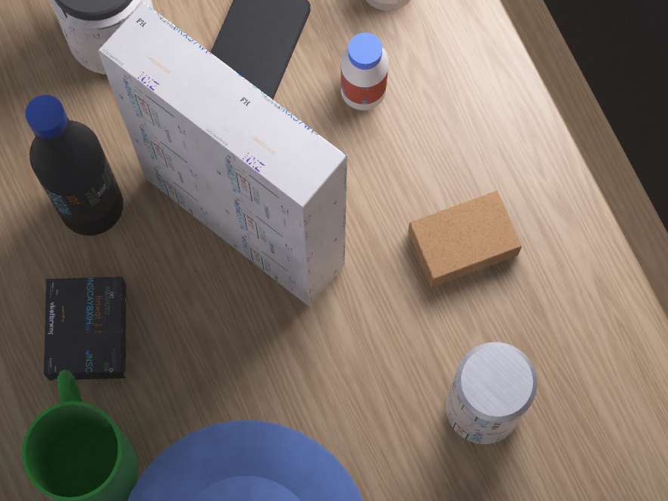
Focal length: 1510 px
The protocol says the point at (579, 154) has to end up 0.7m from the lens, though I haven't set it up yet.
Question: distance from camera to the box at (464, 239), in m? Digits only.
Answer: 1.3

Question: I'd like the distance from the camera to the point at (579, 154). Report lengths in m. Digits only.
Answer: 1.4

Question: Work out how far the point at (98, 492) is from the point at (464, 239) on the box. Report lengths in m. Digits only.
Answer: 0.4

